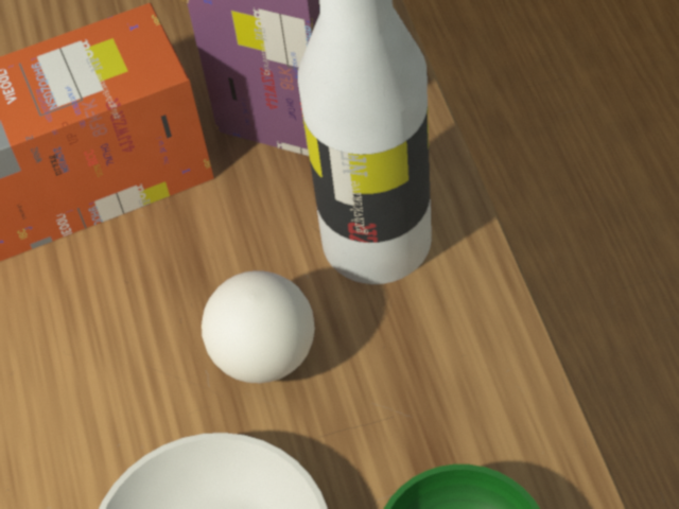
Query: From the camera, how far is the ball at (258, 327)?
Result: 0.667 m
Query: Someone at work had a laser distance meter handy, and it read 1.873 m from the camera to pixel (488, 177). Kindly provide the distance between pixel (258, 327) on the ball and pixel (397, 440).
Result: 0.092 m
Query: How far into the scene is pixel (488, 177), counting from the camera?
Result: 1.873 m
